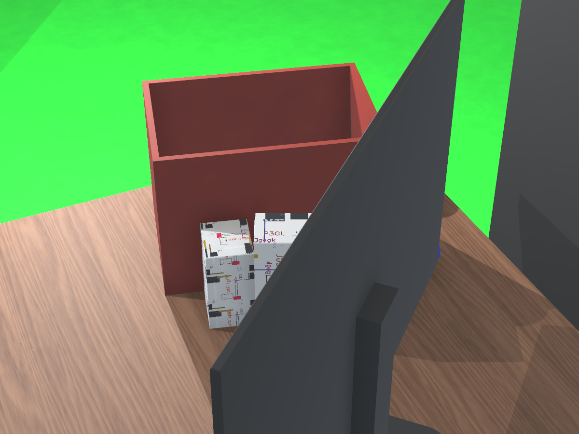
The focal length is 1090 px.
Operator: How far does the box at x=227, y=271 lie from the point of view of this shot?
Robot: 1.38 metres
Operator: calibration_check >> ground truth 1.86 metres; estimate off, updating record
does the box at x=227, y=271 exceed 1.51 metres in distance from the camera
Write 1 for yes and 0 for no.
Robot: 1
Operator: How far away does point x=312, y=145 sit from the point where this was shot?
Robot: 1.86 metres
